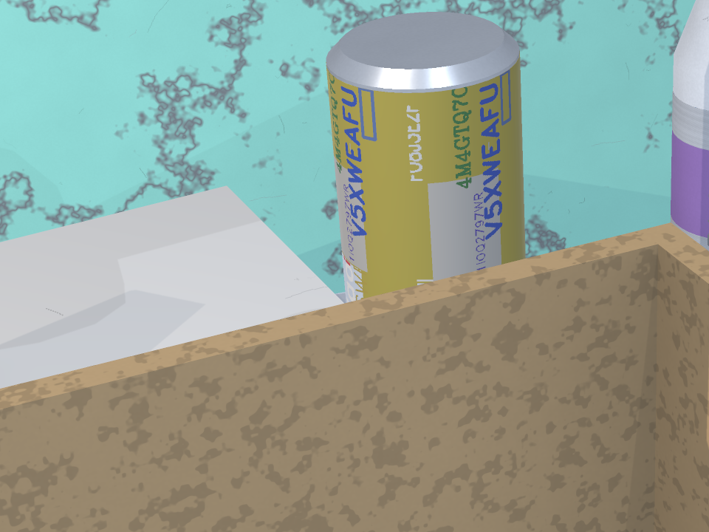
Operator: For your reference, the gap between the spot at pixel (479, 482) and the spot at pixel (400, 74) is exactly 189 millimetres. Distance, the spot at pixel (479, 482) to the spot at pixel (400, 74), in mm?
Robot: 189 millimetres
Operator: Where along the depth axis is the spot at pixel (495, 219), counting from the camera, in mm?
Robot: approx. 461 millimetres
